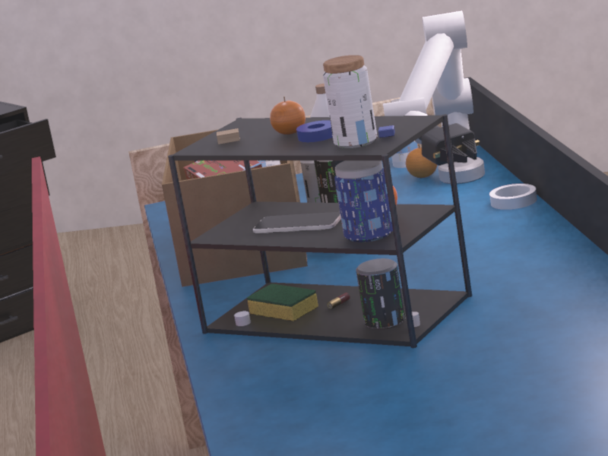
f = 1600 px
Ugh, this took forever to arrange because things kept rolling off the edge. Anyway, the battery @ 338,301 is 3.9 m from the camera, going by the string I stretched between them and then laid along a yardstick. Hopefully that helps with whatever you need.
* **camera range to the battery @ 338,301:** 3.9 m
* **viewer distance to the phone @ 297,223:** 3.82 m
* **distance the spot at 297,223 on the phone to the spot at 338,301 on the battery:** 0.23 m
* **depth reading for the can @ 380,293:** 3.68 m
